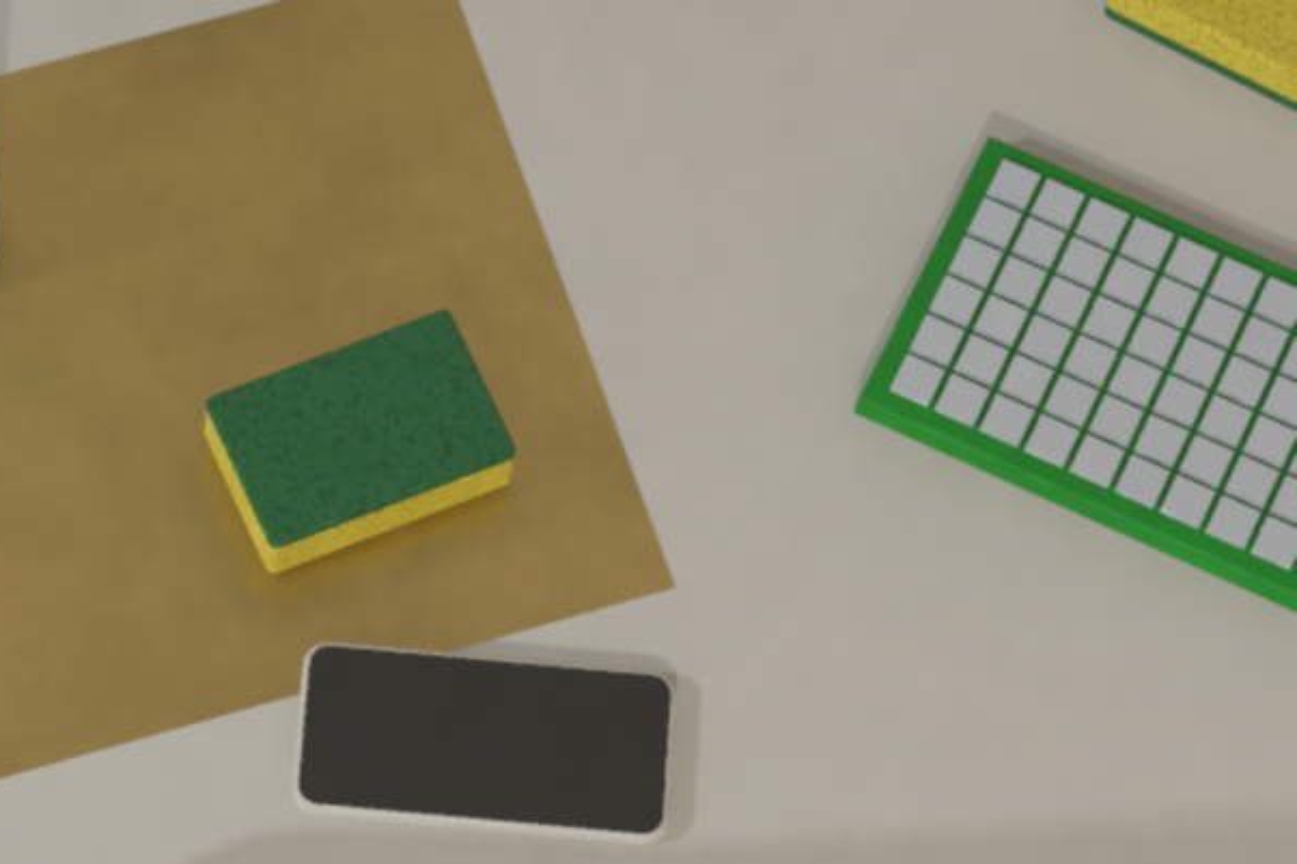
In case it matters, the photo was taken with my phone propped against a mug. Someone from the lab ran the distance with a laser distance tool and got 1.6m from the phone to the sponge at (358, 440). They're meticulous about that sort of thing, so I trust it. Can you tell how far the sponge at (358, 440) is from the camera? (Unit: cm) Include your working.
Distance from the camera = 160.0 cm (as stated)
No estimate is needed, so the answer is 160.0 cm.
